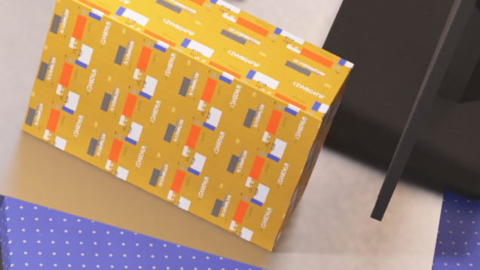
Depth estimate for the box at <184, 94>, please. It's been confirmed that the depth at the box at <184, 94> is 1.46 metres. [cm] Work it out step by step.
Depth: about 146.0 cm (given)
So the depth is 146.0 cm.
